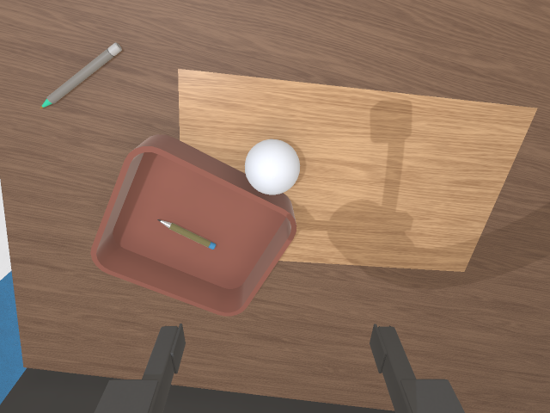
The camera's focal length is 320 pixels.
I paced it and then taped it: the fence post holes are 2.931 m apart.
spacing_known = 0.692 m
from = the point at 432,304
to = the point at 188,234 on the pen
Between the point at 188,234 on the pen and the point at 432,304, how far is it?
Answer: It comes to 0.692 m.
